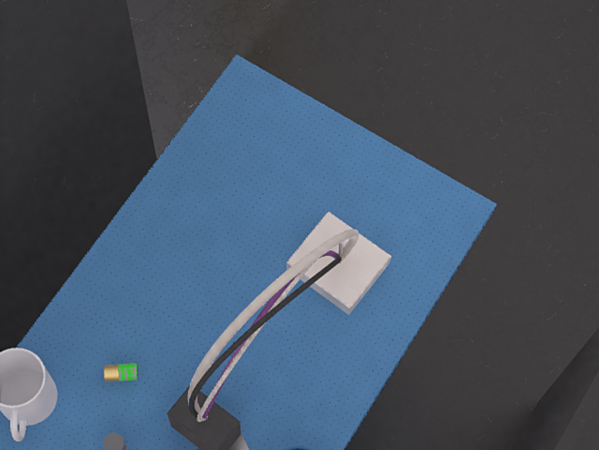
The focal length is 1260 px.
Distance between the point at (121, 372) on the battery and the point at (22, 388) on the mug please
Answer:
I get 0.5 ft.
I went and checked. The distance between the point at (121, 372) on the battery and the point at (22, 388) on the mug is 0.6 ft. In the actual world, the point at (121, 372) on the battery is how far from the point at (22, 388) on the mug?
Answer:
The answer is 0.6 ft.
